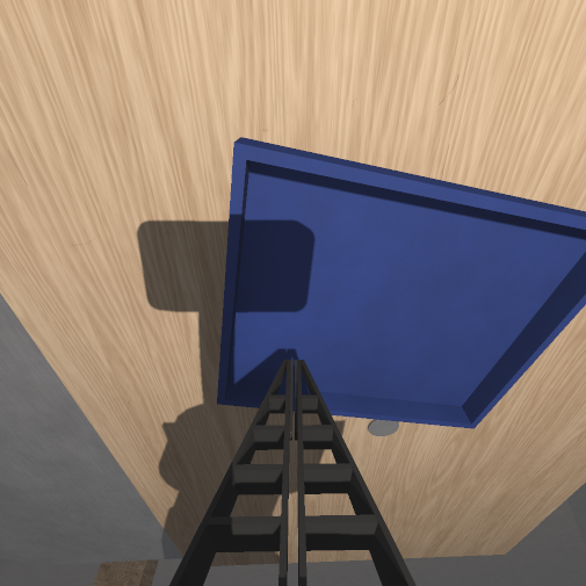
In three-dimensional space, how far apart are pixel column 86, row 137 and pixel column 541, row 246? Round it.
Around 0.2m
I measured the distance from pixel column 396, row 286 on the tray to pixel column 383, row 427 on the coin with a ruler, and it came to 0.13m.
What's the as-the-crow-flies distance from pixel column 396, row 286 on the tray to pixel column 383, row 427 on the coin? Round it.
0.13m
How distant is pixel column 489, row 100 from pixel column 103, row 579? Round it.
Around 2.43m
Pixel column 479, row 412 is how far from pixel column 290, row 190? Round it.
Around 0.19m
